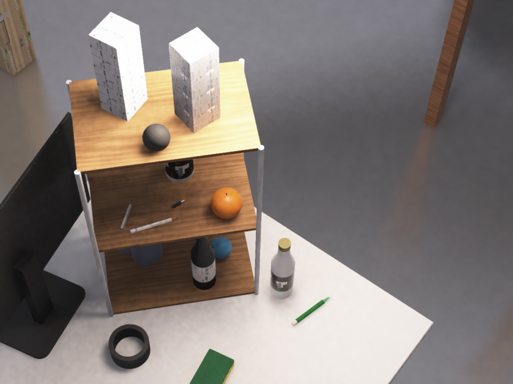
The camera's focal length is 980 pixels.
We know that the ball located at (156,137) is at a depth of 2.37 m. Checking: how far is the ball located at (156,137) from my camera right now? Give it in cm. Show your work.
Depth = 237.0 cm (from the question)
Answer: 237.0 cm
